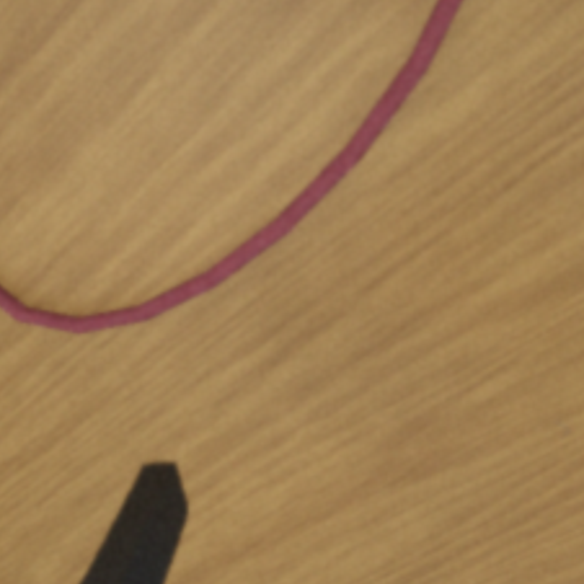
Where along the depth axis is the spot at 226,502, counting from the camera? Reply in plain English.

The depth of the spot at 226,502 is 15.9 cm.

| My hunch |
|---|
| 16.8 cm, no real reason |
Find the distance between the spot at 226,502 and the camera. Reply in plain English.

The z-distance from the camera to the spot at 226,502 is 15.9 cm.

